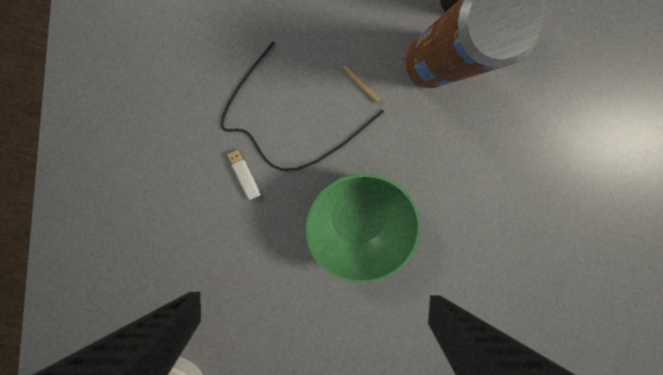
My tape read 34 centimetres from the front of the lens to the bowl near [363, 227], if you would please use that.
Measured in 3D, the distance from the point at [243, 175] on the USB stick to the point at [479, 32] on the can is 24.1 centimetres.
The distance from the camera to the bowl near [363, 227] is 34 centimetres.
